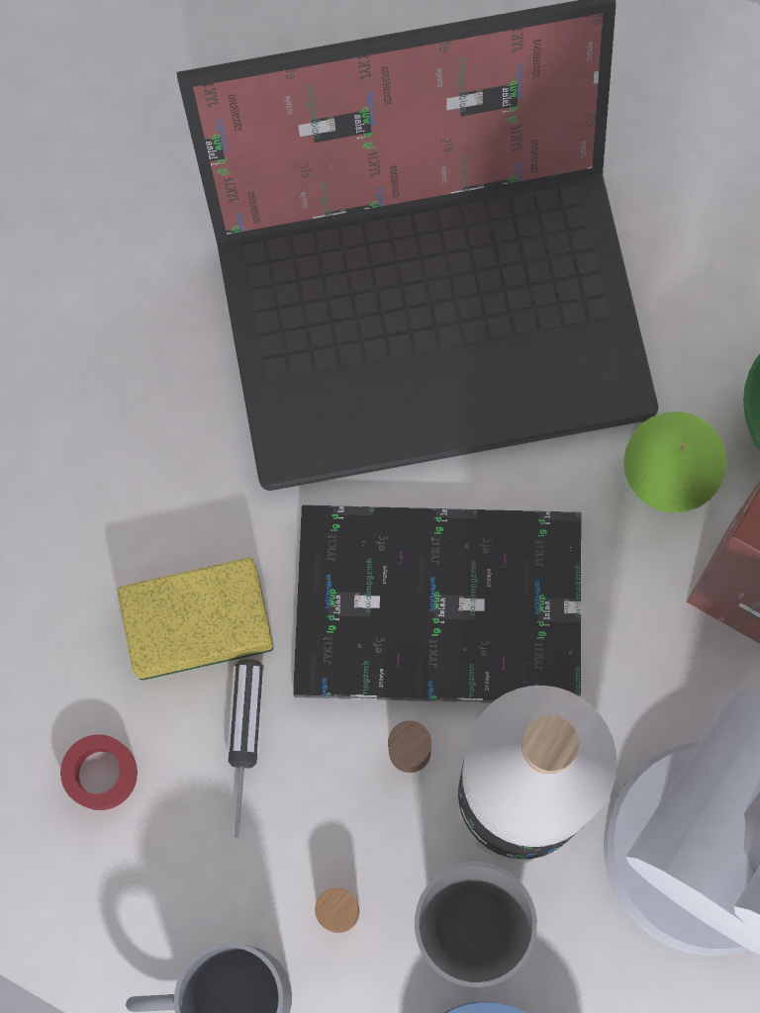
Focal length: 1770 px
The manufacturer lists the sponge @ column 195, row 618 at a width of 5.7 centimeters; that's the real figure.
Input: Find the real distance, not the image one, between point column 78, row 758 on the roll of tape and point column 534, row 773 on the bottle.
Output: 33.5 centimeters
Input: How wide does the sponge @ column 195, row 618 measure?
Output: 5.7 centimeters
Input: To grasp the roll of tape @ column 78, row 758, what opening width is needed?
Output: 4.4 centimeters
